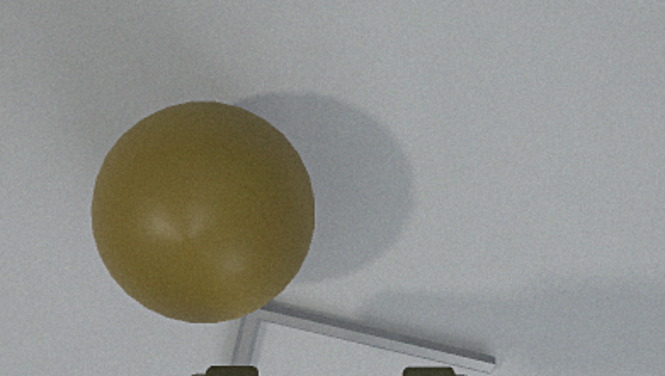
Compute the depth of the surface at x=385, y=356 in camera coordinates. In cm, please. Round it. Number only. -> 17
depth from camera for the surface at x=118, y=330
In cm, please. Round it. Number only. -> 17
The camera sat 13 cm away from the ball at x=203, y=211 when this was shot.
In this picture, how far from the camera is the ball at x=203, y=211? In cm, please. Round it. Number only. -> 13
